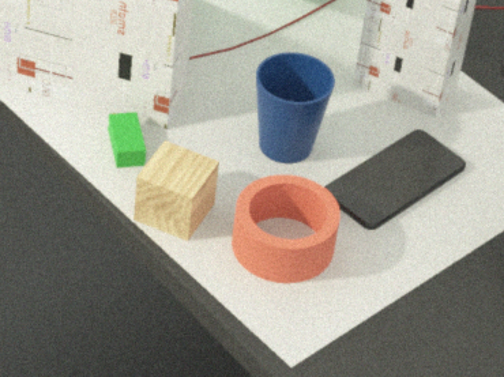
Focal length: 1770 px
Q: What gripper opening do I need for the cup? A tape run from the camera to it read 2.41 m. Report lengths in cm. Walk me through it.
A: Distance ≈ 241.0 cm (from the question)
Endpoints: (258, 107), (326, 107)
Apparent size = 326 - 258 = 68 px
Real size = distance · apparent size / focal length = 241.0 · 68 / 1770 = 9.3 cm
